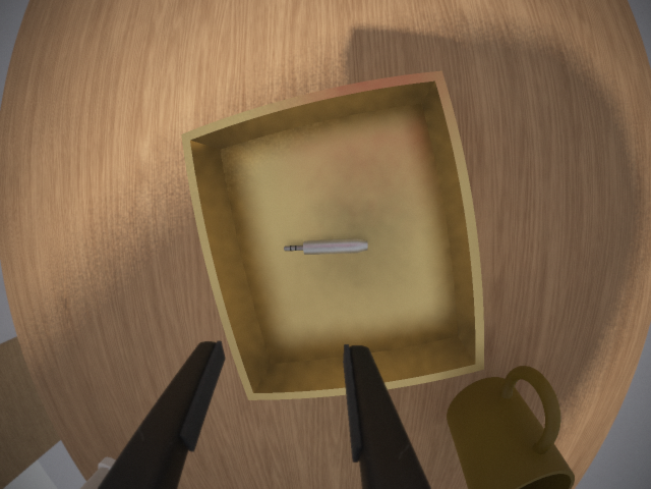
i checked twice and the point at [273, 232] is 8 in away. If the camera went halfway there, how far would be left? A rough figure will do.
4 in
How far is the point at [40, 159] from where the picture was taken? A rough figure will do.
9 in
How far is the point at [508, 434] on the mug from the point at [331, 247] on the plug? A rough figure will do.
7 in
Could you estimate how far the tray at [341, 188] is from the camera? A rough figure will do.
8 in
